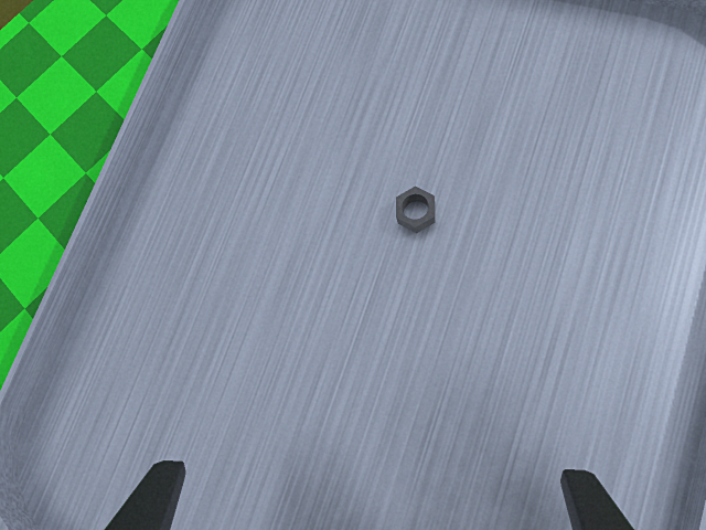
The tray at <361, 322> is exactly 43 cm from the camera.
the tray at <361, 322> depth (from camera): 43 cm
